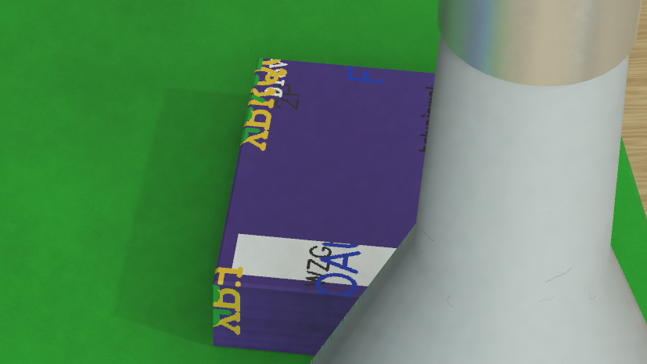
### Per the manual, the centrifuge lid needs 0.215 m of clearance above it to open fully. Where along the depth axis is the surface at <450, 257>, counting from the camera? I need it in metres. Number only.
0.371

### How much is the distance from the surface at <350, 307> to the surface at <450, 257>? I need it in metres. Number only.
0.303

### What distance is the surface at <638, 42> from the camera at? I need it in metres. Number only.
2.129

